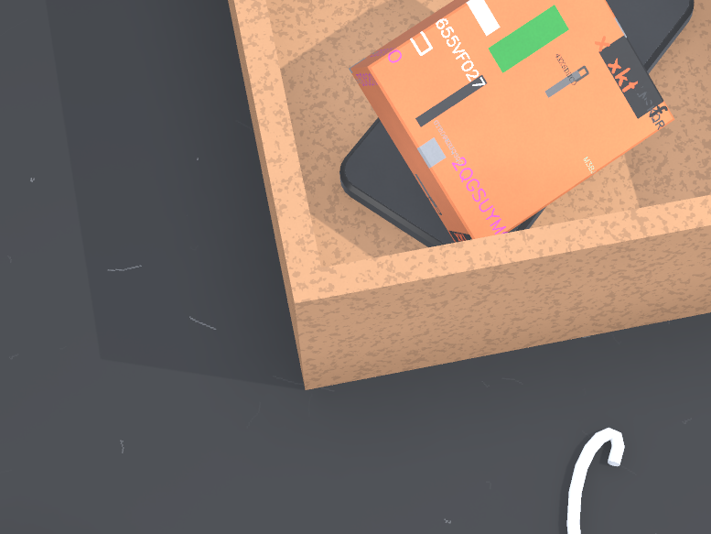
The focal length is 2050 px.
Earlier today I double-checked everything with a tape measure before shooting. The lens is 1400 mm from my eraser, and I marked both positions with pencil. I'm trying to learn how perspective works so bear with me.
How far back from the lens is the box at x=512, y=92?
About 700 mm

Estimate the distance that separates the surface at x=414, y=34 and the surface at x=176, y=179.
About 115 mm

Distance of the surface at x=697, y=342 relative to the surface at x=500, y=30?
About 131 mm

